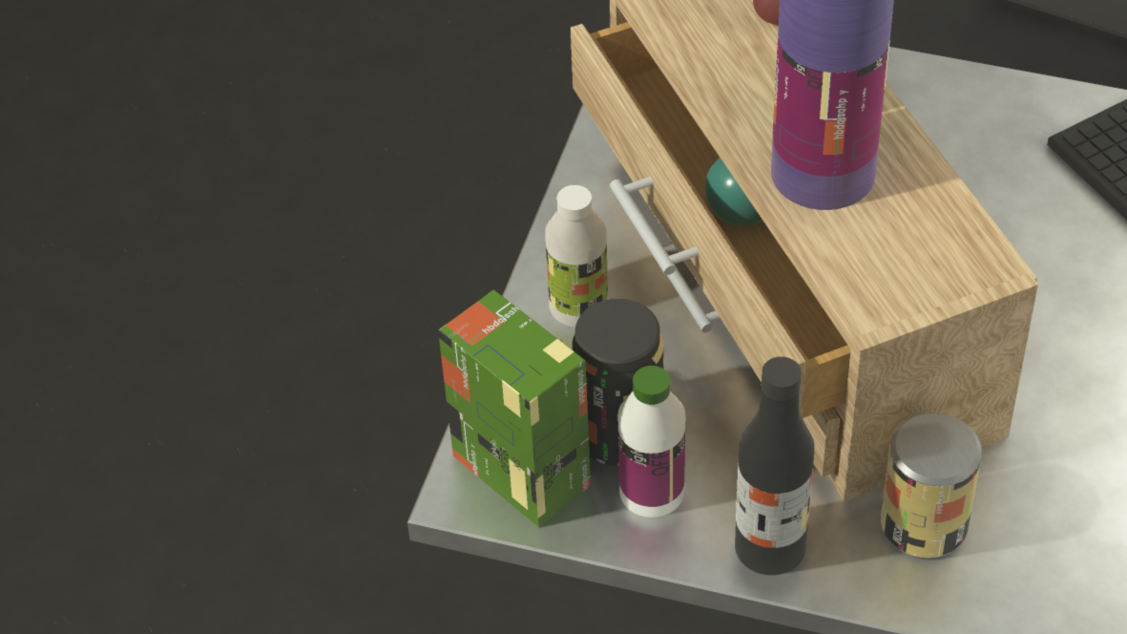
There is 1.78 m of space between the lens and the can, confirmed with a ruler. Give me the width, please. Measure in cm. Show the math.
Depth = 178.0 cm, as given
Opposite edges: (885, 477), (974, 493)
Size in the image = √((974 - 885)² + (493 - 477)²) = 90 px
Focal length ≈ 2250 px
True size = depth · size in the image / focal length = 178.0 · 90 / 2250 = 7.1 cm
